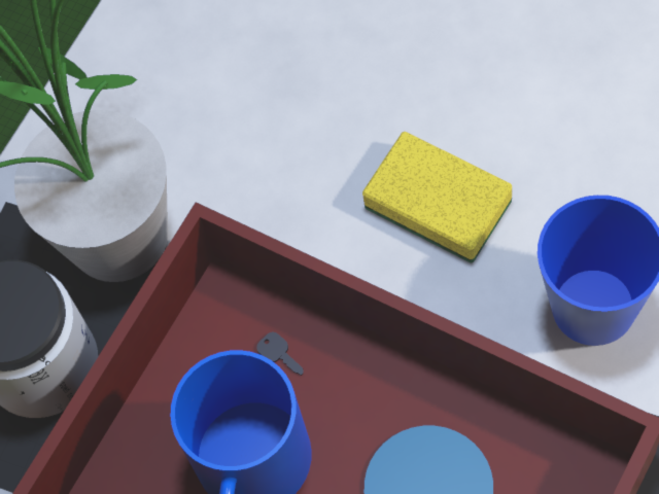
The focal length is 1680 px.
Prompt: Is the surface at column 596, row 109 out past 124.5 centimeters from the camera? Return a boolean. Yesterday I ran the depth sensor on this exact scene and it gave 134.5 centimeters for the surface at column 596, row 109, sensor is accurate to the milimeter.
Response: true

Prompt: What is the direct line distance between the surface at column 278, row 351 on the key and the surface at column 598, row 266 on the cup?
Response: approximately 25.3 centimeters

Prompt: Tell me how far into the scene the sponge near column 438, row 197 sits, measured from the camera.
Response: approximately 129.5 centimeters

